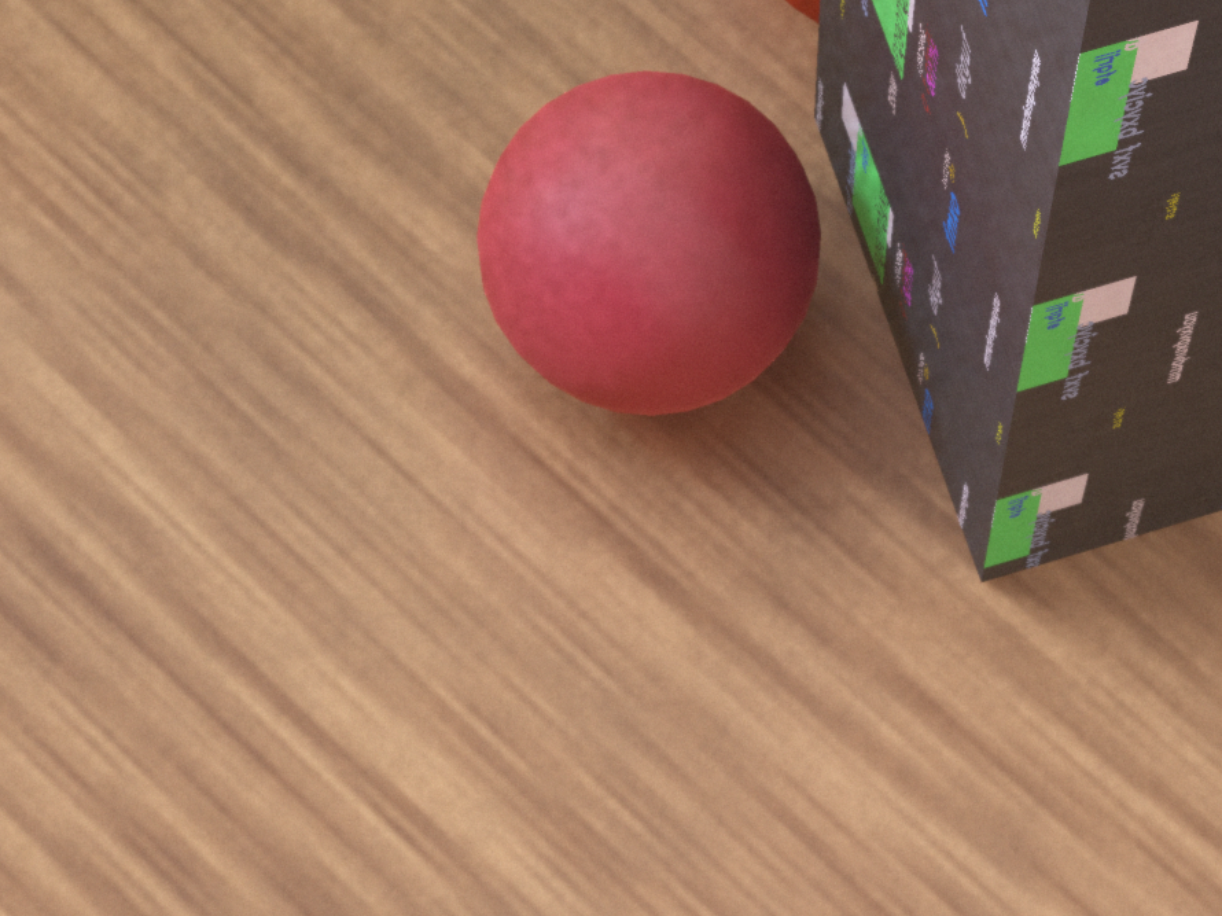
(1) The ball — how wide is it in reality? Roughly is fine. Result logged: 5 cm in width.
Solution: 5 cm wide.
